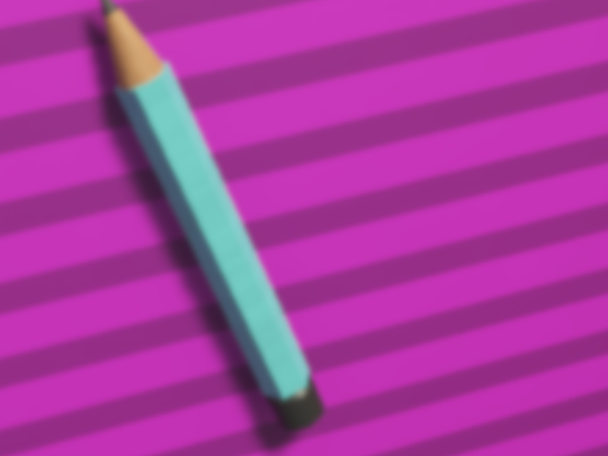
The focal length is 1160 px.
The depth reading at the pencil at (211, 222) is 19 cm.
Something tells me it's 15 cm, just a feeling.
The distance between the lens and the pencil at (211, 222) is 19 cm.
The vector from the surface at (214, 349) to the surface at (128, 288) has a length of 2 cm.
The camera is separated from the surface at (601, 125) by 22 cm.
